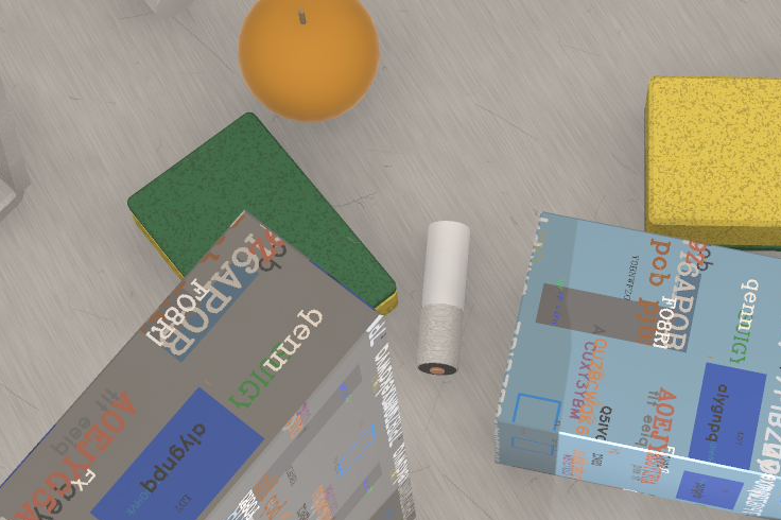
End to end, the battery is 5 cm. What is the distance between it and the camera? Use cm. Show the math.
True size = 5.0 cm (your figure)
Edges: (436, 373), (450, 221)
Apparent size = √((450 - 436)² + (373 - 221)²) = 153 px
Focal length ≈ 2190 px
Distance = focal length · true size / apparent size = 2190 · 5.0 / 153 = 71.6 cm
